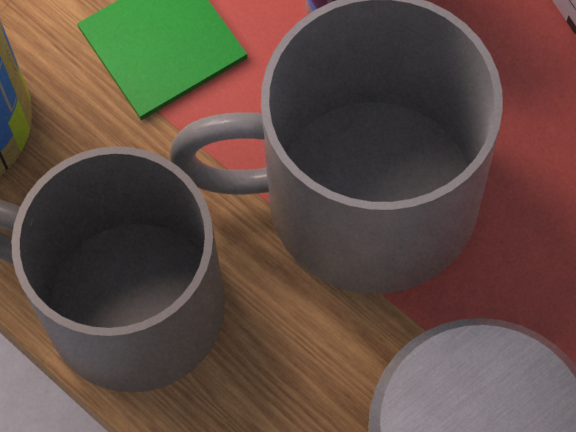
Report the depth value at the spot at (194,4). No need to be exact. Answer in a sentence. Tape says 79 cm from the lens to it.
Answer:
Relative to the camera, the spot at (194,4) sits at a depth of 79 cm.
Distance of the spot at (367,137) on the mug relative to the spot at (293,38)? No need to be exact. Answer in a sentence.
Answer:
From the spot at (367,137) on the mug to the spot at (293,38) it is 11 cm.
